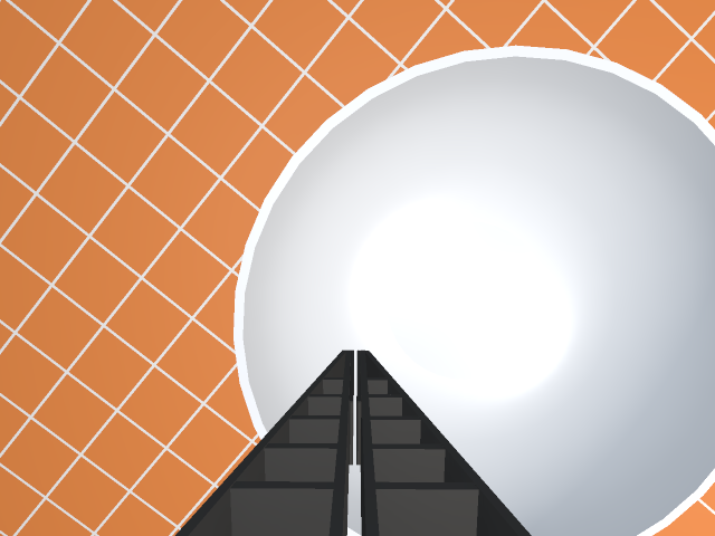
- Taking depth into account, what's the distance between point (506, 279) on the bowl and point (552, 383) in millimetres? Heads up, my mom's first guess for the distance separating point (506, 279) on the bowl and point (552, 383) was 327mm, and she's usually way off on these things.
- about 49mm
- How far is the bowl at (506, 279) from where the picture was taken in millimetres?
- about 184mm
